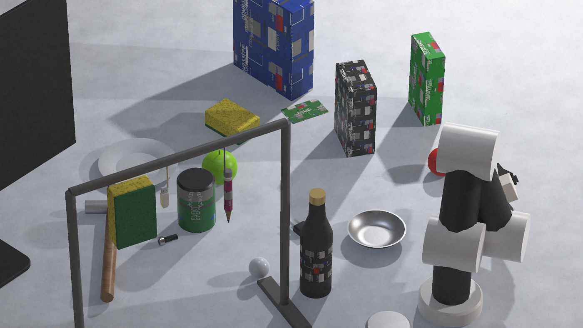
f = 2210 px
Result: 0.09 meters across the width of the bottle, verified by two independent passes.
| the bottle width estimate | 0.09 meters |
